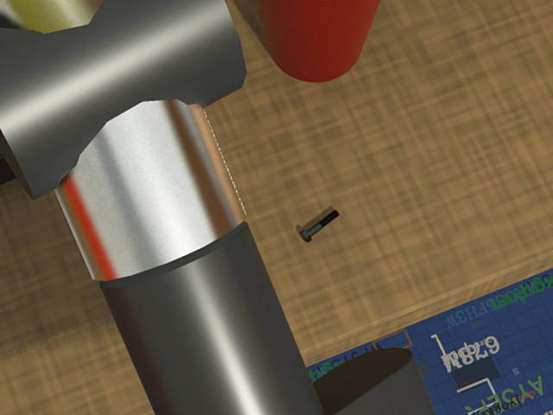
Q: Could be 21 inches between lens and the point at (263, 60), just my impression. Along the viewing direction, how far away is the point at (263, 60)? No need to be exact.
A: 28 inches
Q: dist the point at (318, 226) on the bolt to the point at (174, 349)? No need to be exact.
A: 11 inches
